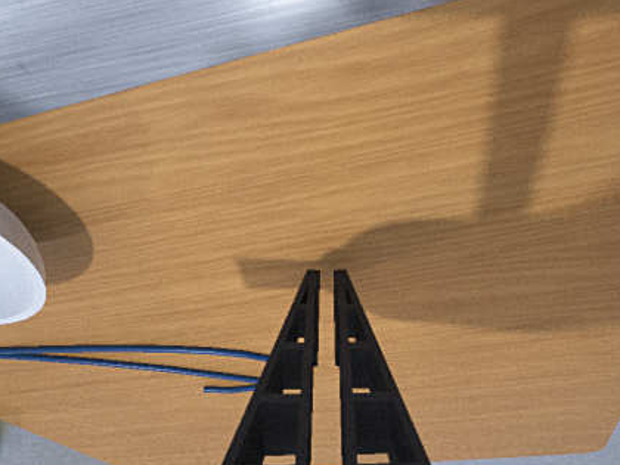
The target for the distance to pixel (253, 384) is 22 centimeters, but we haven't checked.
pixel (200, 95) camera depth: 11.1 centimeters.
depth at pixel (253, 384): 25.6 centimeters.
